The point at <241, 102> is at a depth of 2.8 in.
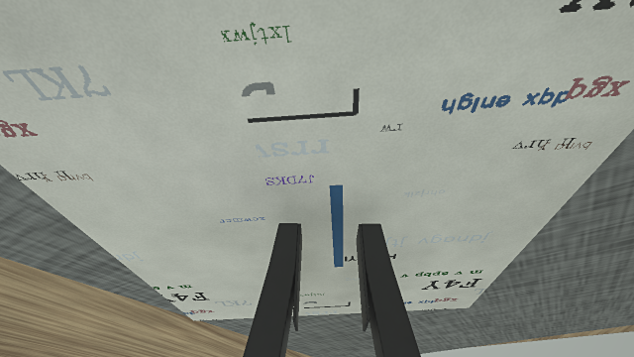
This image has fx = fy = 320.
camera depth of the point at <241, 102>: 2.8 in
